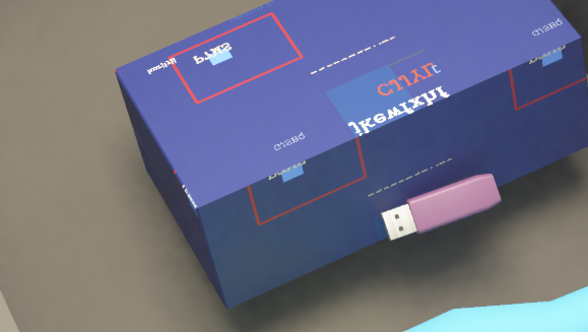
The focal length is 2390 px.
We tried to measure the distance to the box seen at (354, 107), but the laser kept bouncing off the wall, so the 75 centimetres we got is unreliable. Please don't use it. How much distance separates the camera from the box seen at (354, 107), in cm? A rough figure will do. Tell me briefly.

98 centimetres.

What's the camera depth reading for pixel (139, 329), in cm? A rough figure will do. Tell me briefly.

Somewhere near 103 centimetres.

